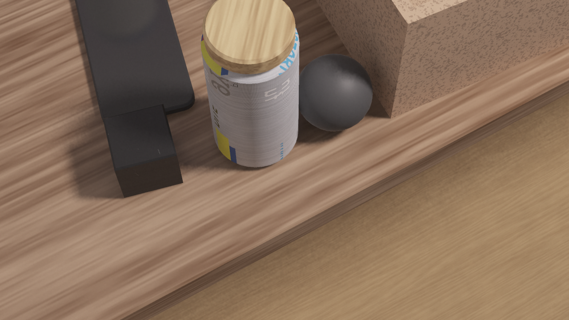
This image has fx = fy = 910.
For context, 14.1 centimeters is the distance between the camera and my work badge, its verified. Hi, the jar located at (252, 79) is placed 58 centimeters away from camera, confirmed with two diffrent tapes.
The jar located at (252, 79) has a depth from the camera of 58 centimeters.
